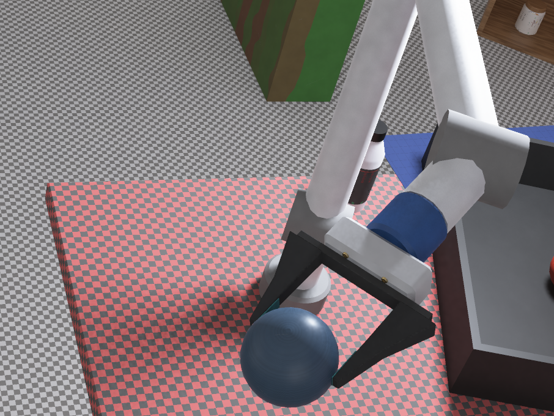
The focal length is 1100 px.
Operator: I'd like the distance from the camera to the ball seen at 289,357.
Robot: 0.713 m
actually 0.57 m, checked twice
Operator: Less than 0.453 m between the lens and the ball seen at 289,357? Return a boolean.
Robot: False
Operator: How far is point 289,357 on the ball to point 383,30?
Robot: 0.362 m
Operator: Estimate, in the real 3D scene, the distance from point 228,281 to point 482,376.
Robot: 0.239 m
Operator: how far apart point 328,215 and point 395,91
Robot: 1.514 m
